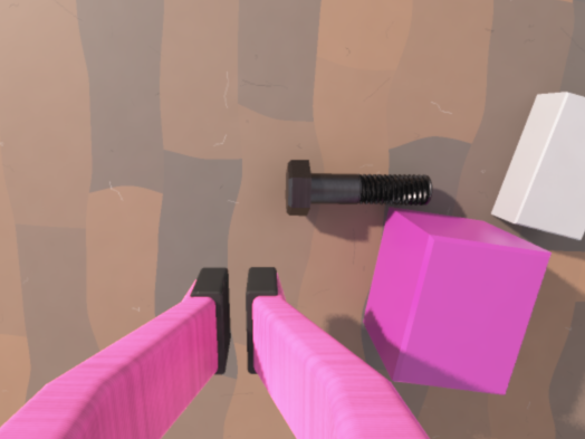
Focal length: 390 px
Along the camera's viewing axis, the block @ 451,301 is 129 mm out.
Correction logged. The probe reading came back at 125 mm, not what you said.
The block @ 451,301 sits 125 mm from the camera.
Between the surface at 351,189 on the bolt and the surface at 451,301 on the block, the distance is 48 mm.
